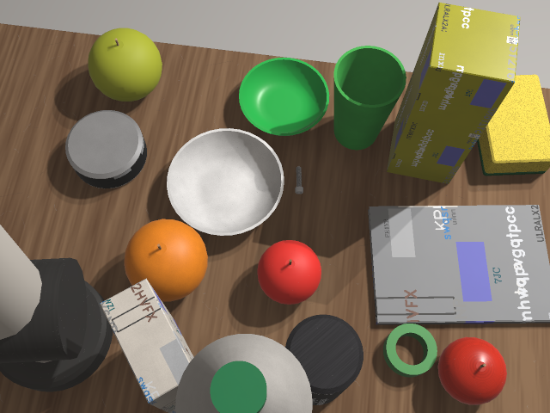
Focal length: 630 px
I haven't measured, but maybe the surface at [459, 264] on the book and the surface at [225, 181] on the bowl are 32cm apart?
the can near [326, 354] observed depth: 53cm
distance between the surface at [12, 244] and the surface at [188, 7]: 141cm
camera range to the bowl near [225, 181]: 71cm
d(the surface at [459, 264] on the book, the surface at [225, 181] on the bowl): 27cm
